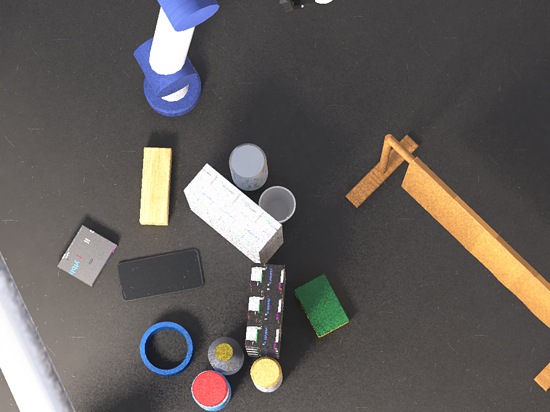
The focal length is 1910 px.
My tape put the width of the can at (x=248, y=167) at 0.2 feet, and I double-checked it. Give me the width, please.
0.2 feet
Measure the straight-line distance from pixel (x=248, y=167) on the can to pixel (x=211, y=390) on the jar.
approximately 1.2 feet
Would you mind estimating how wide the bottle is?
approximately 0.2 feet
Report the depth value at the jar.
approximately 10.3 feet
